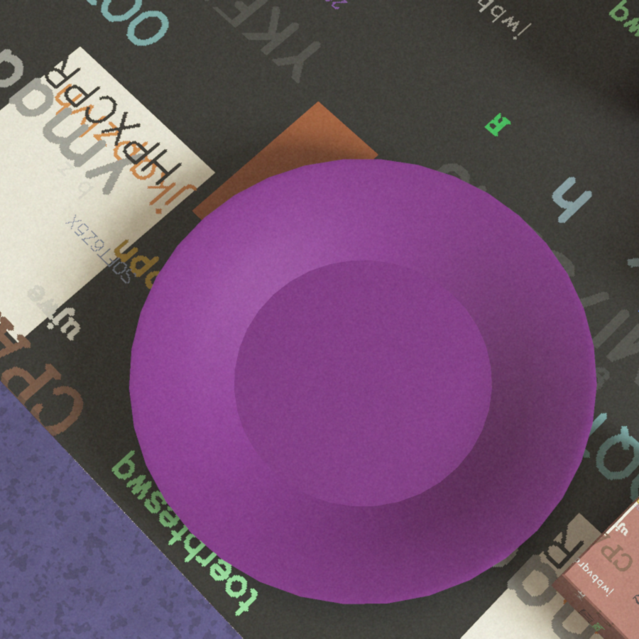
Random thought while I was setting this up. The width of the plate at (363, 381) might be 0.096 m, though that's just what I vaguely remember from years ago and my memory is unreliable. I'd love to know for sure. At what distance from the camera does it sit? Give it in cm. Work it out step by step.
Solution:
True span ≈ 19.5 cm
Edges: (130, 381), (596, 381)
Span in the image = 596 − 130 = 466 px
Focal length ≈ 1230 px
Depth = focal length × true span / span in the image = 1230 × 19.5 / 466 = 51.5 cm
